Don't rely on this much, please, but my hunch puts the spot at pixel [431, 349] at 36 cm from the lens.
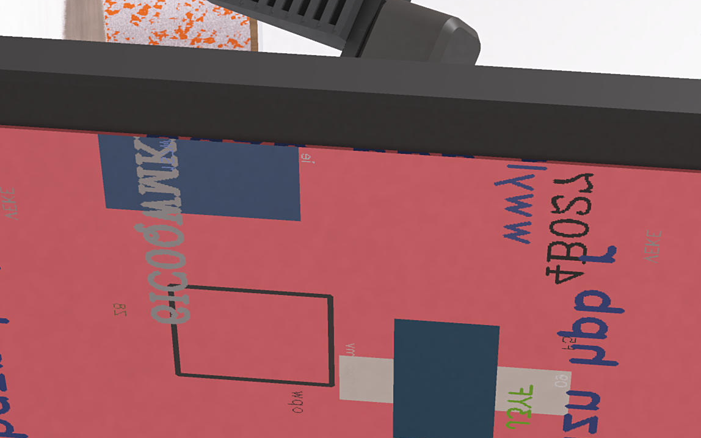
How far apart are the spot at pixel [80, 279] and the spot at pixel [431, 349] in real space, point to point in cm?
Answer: 4.9
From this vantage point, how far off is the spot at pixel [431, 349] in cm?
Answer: 34.9
